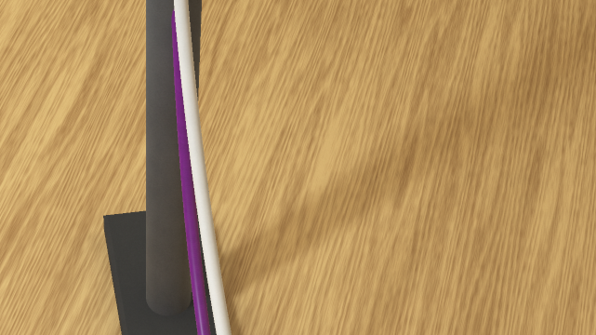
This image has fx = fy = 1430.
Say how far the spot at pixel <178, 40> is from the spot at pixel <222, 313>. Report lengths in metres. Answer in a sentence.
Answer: It comes to 0.108 m.
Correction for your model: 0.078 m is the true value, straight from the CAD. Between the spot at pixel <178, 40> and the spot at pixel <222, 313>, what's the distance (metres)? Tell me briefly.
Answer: From what you told me, 0.078 m.
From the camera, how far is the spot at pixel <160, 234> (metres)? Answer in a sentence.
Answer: That's 0.486 m.
